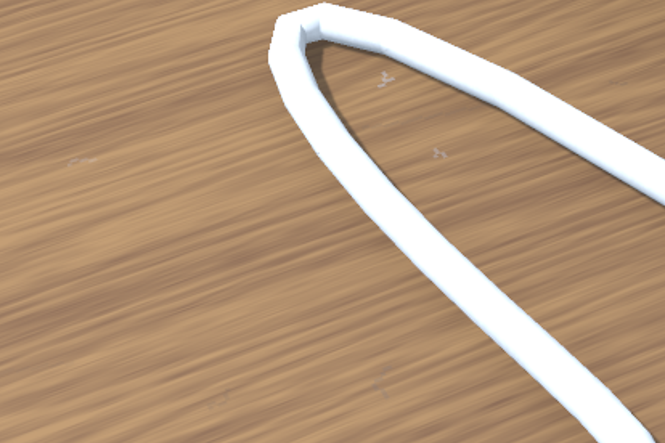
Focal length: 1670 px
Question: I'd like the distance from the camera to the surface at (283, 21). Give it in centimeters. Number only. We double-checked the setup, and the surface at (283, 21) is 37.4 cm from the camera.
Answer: 37.4

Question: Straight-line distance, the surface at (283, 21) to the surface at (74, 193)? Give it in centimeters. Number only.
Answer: 6.2

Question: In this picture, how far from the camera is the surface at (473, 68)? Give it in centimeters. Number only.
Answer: 36

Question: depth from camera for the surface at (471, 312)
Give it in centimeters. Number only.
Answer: 31.5

